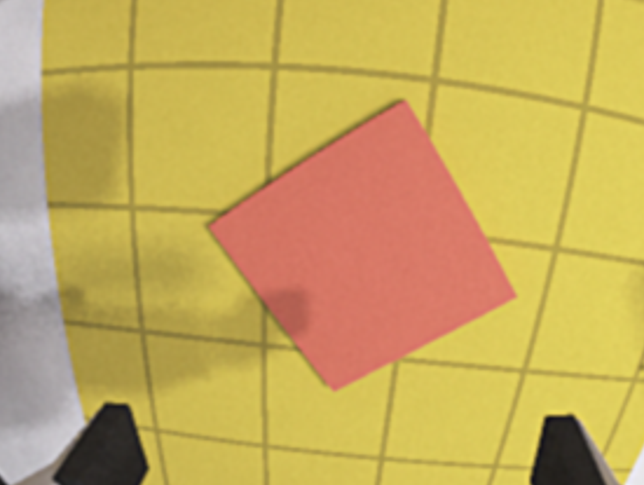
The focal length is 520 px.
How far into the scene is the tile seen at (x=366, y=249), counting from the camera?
Approximately 0.19 meters
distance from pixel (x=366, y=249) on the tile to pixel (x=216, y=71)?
Approximately 0.085 meters
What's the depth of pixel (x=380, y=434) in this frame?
Approximately 0.222 meters
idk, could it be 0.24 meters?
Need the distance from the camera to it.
Approximately 0.222 meters
